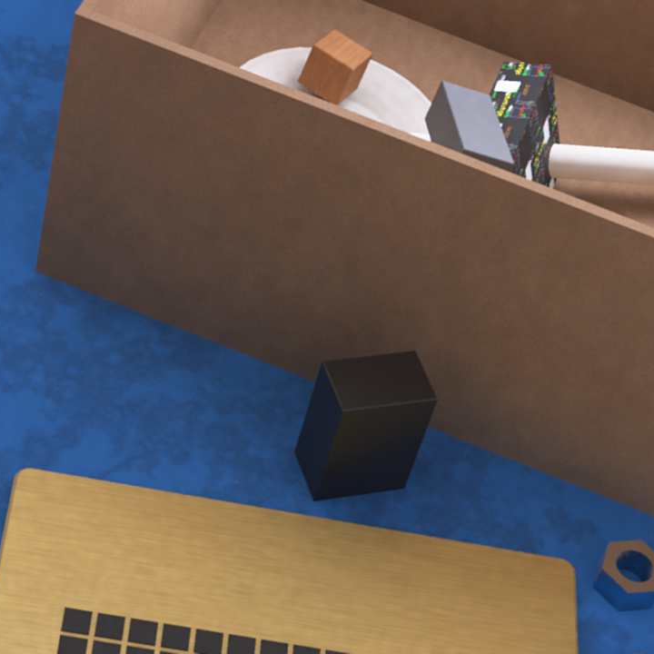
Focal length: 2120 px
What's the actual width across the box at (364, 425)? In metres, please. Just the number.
0.08

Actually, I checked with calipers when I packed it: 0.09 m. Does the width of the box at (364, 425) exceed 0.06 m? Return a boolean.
true

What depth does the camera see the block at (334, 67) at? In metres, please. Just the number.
1.62

